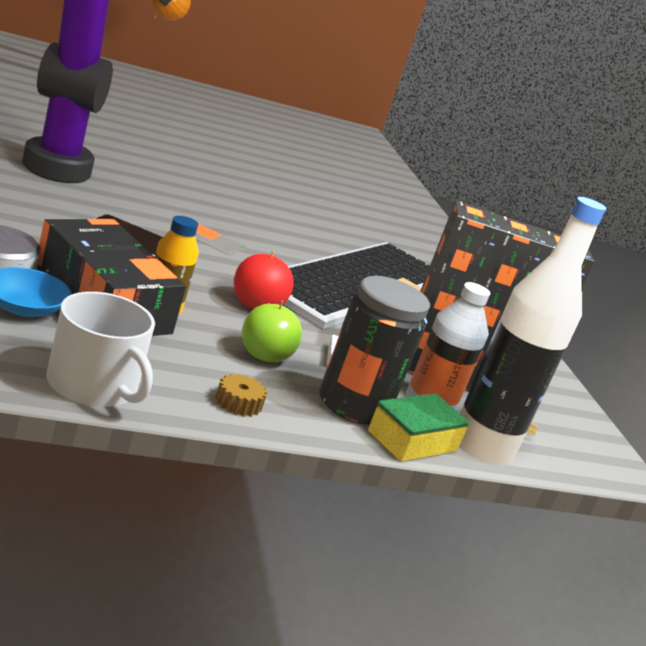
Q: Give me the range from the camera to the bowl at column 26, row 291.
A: about 42.9 inches
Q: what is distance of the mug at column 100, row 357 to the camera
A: about 36.1 inches
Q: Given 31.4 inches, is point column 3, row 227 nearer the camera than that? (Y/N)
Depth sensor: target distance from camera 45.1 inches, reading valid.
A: N
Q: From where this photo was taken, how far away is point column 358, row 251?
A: about 58.9 inches
